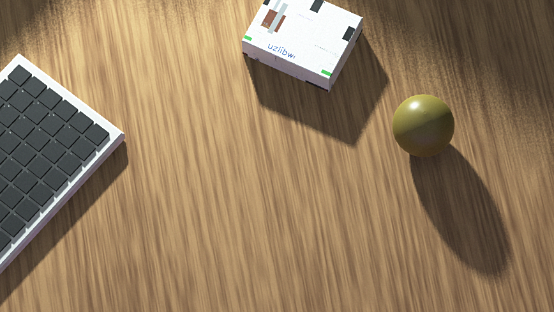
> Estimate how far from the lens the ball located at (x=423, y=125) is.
180 cm
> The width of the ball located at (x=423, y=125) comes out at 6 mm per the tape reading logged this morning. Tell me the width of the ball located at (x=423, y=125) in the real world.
That 6 mm doesn't fit this picture. I'd estimate 6 cm.
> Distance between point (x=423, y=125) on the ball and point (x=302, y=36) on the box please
15 cm
